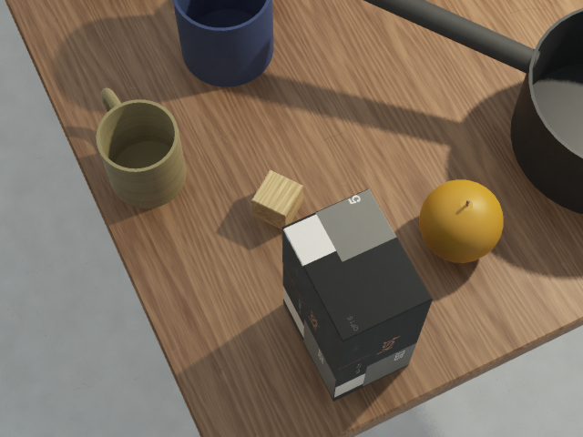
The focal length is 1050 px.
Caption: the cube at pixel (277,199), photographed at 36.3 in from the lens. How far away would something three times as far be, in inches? 108.9
